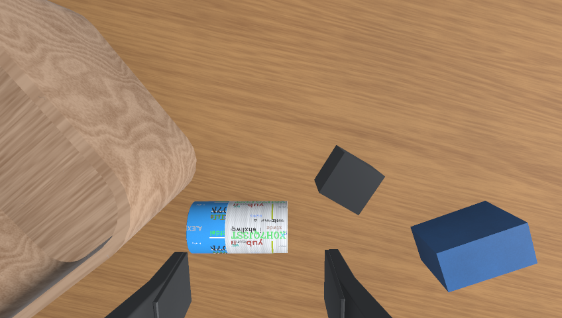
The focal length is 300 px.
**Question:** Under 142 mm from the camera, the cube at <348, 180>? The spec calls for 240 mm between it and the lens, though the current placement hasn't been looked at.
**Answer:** nope

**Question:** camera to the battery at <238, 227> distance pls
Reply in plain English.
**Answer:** I'd say 177 mm.

